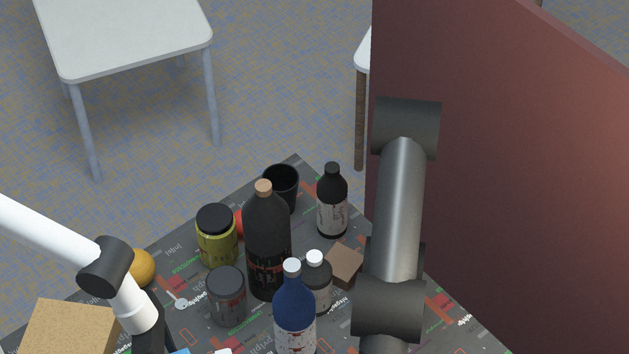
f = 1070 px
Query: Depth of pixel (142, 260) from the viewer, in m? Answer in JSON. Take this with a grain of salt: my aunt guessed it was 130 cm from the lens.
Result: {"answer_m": 2.06}
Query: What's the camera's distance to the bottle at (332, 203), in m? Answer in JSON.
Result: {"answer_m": 2.08}
